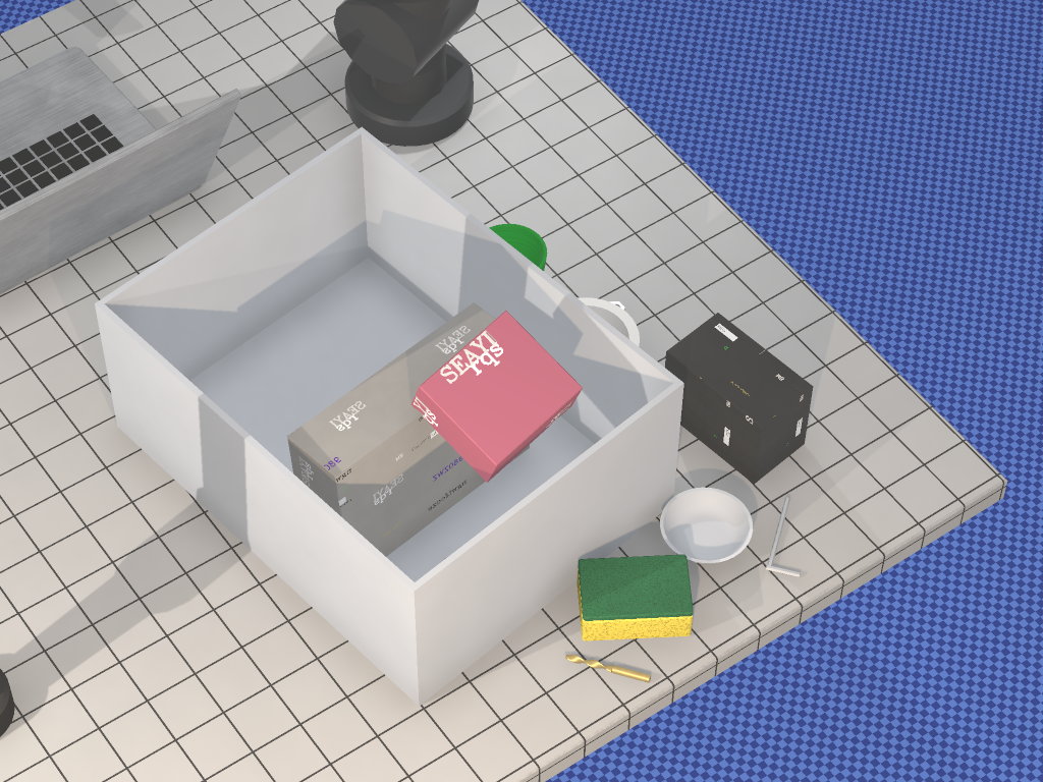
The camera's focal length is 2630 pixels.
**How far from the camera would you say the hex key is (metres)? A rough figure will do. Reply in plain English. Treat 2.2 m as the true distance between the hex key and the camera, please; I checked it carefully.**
The hex key has a depth from the camera of 2.2 m.

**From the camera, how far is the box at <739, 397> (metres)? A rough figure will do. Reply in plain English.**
The box at <739, 397> has a depth from the camera of 2.2 m.

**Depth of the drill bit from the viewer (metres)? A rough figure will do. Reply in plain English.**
The z-distance from the camera to the drill bit is 2.1 m.

